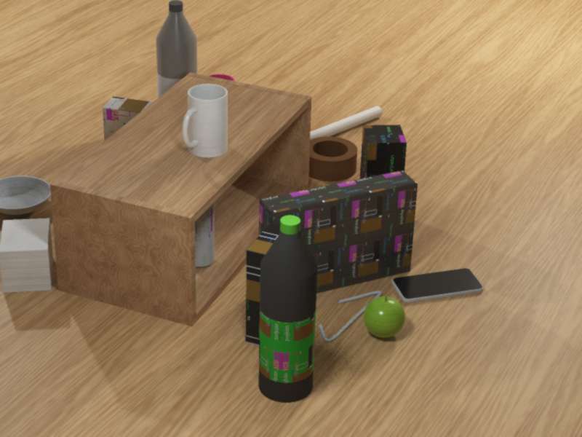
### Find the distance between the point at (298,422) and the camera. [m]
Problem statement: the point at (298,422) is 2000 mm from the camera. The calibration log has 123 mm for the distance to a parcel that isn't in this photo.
2 m.

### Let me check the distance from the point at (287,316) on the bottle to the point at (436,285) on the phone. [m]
0.47 m.

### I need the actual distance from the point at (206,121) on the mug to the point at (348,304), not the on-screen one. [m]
0.42 m.

